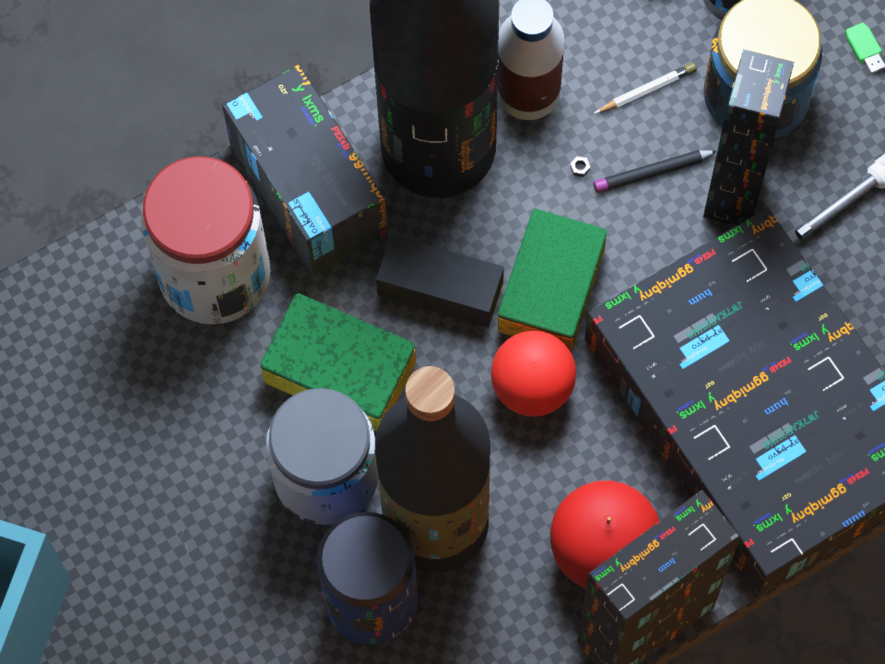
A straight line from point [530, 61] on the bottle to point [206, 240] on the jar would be 0.28 m long.
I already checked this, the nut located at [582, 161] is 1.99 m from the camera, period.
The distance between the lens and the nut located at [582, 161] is 1.99 m.
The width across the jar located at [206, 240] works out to 0.08 m.
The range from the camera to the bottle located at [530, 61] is 1.92 m.
